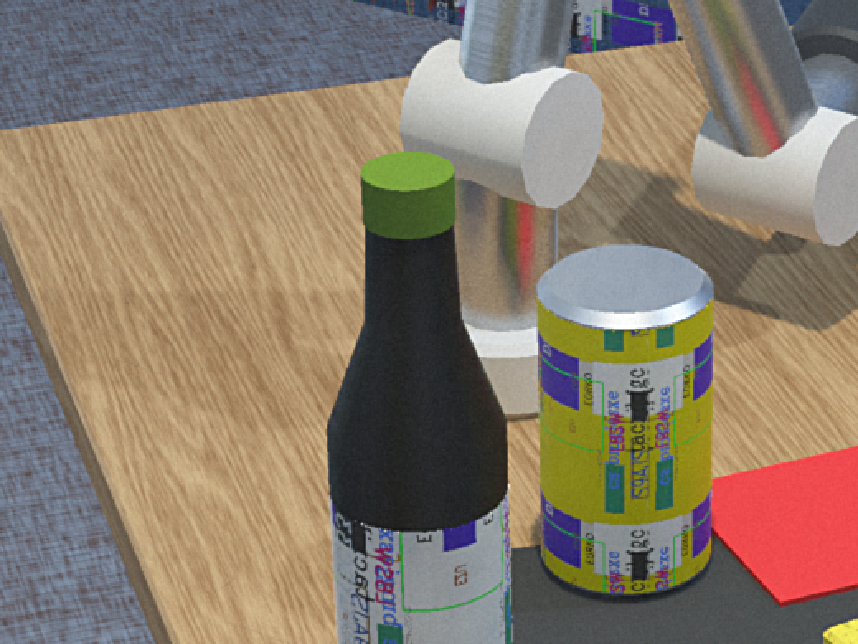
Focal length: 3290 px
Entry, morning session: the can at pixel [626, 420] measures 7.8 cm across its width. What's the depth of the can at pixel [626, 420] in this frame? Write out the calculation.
True size = 7.8 cm (from the question)
Opposite edges: (540, 421), (711, 421)
Size in pixels = 711 - 540 = 171 px
Distance from the camera = focal length × true size / size in pixels = 3290 × 7.8 / 171 = 150.1 cm
